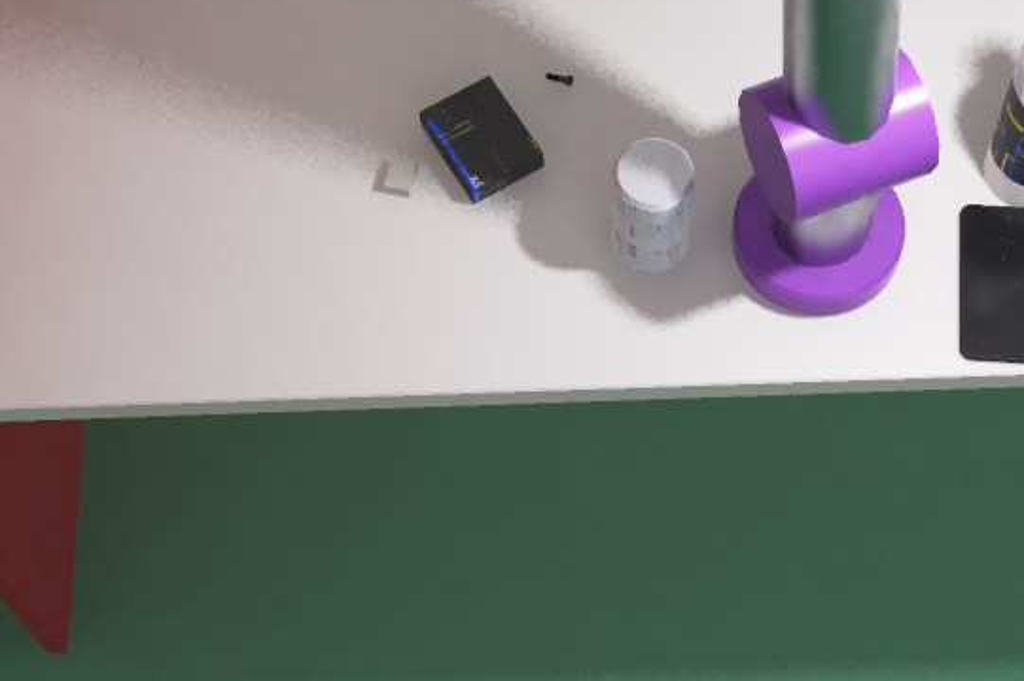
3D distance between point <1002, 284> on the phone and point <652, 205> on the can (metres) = 0.32
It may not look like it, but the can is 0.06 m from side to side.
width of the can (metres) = 0.06
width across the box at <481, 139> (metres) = 0.07
